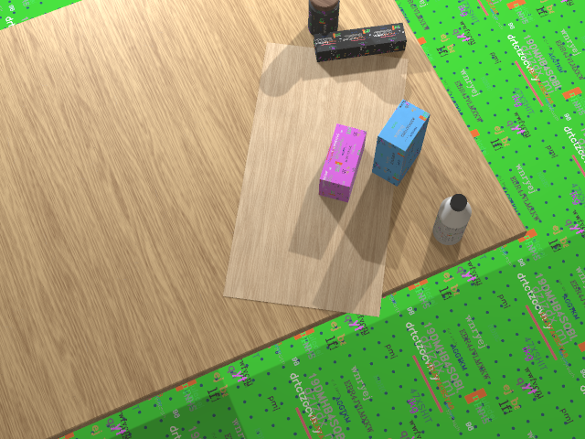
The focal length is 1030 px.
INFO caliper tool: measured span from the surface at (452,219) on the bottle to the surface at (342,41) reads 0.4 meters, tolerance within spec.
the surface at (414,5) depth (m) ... 2.67
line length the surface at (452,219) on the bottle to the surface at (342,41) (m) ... 0.4
